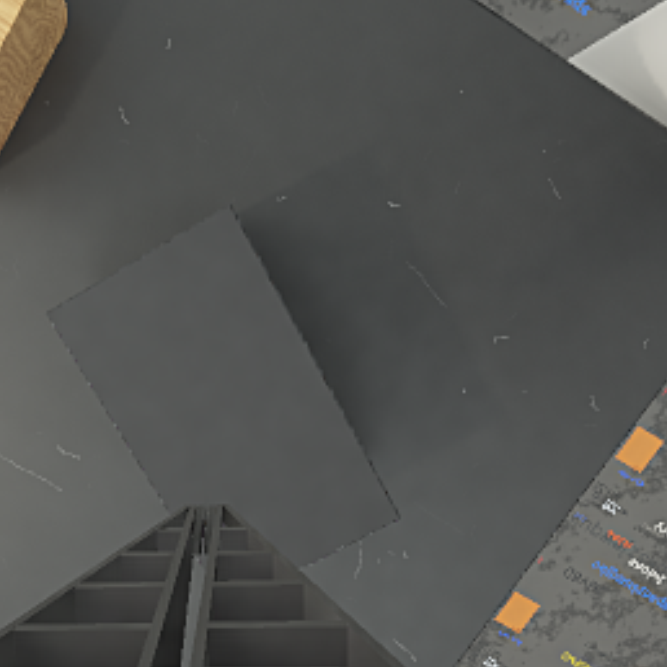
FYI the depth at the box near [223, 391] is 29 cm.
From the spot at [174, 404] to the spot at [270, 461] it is 5 cm.
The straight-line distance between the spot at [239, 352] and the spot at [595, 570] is 133 cm.
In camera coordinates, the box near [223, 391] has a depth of 29 cm.
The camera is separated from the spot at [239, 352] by 29 cm.
